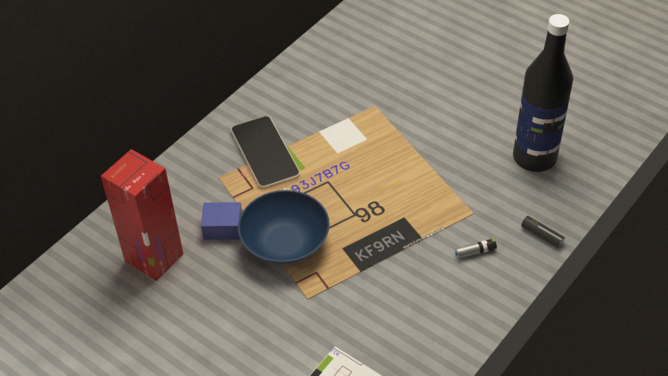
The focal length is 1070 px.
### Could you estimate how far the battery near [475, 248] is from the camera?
approx. 1693 millimeters

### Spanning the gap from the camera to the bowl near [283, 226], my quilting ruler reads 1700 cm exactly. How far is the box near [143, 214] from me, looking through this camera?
approx. 1566 millimeters

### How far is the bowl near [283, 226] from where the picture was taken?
It looks closer to 1744 millimeters, so I'd double-check that 1700 cm.

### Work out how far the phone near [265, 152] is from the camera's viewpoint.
approx. 1847 millimeters

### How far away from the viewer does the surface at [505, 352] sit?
approx. 1053 millimeters

